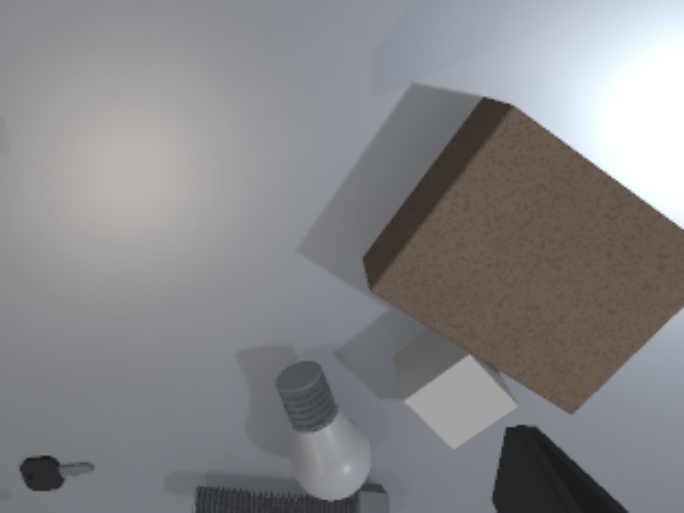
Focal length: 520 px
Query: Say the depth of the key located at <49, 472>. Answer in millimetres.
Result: 308 mm
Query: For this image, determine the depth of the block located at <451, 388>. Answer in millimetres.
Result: 255 mm
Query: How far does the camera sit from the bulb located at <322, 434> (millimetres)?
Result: 266 mm
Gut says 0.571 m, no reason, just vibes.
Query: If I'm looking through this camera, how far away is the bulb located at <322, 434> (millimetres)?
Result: 266 mm
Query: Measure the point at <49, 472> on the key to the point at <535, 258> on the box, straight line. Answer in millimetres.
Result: 300 mm
